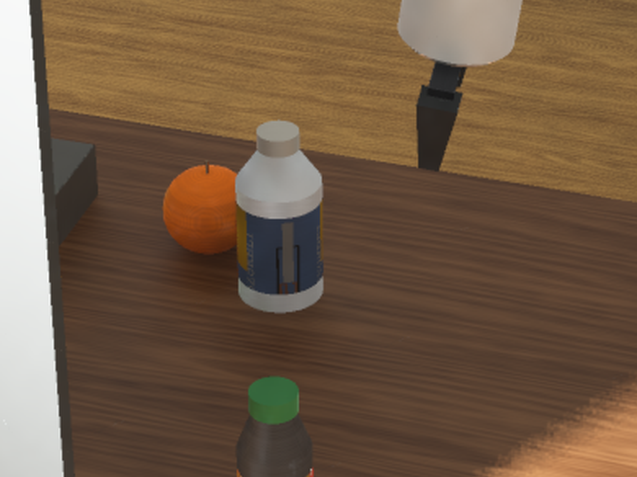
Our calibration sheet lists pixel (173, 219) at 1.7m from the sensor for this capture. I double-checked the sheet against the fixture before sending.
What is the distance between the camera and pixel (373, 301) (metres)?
1.67m
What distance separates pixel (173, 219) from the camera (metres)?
1.7m
